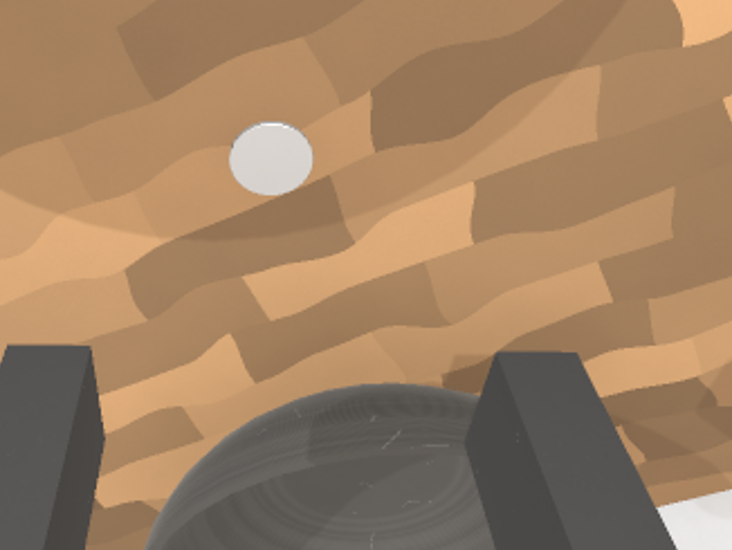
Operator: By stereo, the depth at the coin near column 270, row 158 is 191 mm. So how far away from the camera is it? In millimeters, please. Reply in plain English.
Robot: Along the camera's viewing axis, the coin near column 270, row 158 is 191 mm out.
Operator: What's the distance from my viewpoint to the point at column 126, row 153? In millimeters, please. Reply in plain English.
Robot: Measured from the camera, the point at column 126, row 153 is 186 mm away.
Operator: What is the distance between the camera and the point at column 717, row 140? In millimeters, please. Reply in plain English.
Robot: The point at column 717, row 140 sits 211 mm from the camera.
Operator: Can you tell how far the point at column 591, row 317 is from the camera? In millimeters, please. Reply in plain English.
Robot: Along the camera's viewing axis, the point at column 591, row 317 is 253 mm out.
